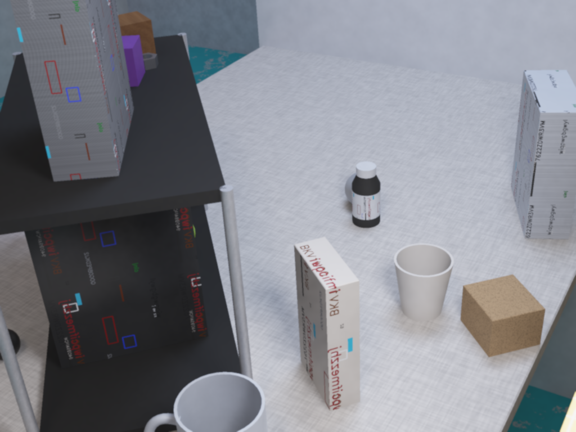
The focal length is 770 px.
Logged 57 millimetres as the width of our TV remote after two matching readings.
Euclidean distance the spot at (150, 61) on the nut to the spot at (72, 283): 306 millimetres
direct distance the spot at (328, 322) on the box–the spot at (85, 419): 298 millimetres
